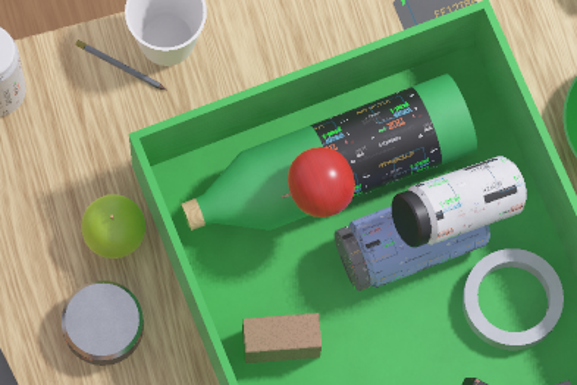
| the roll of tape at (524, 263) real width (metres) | 0.1 |
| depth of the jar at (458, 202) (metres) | 2.69 |
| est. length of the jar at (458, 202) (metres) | 0.14 |
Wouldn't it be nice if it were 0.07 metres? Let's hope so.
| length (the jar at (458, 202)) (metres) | 0.14 |
